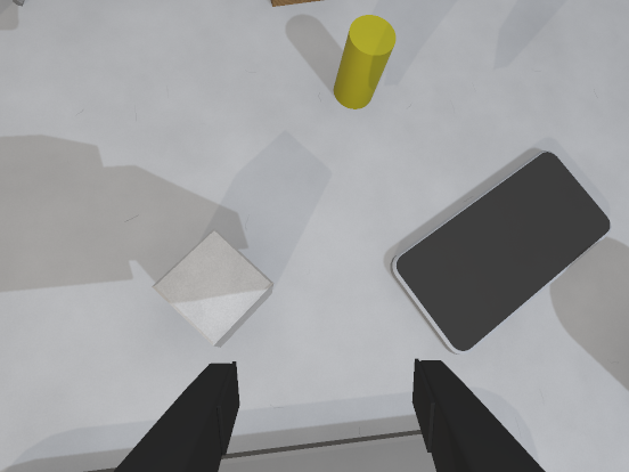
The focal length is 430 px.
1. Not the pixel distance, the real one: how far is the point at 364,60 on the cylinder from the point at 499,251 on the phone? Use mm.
Roughly 146 mm
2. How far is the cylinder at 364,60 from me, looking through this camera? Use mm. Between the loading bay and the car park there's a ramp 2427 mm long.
Roughly 251 mm
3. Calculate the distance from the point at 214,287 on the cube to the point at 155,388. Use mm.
Roughly 73 mm
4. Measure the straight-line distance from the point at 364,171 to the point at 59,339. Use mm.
Roughly 205 mm
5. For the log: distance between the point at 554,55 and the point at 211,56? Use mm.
Roughly 262 mm
